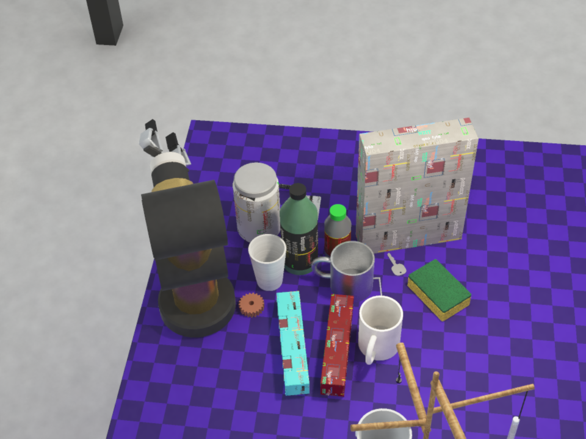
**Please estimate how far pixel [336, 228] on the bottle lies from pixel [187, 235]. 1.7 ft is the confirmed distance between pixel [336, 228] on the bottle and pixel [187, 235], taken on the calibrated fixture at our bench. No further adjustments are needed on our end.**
1.7 ft

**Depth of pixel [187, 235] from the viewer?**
About 6.3 ft

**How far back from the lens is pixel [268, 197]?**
About 7.7 ft

